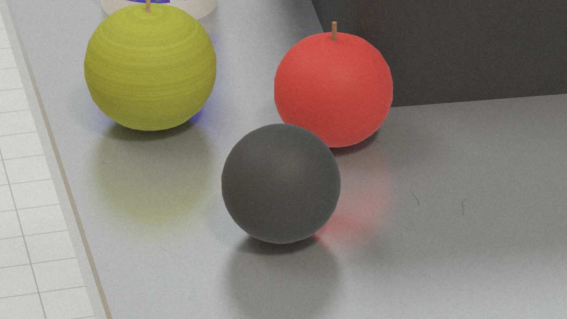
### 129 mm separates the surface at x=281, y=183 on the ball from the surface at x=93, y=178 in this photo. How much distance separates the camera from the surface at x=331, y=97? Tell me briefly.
Depth: 982 mm.

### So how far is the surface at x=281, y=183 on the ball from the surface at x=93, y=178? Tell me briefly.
Straight line: 129 mm.

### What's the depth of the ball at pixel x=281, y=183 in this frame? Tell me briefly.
903 mm from the camera.

